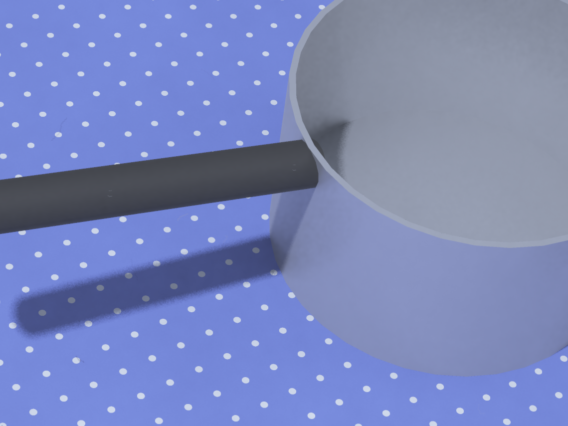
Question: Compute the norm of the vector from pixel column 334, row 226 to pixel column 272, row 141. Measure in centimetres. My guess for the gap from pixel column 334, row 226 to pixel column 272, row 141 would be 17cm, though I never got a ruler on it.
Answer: 13.1cm

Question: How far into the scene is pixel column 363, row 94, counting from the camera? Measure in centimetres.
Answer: 104.8cm

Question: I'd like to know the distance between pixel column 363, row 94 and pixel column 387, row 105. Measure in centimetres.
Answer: 2cm

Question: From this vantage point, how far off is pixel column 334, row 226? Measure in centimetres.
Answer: 92.8cm

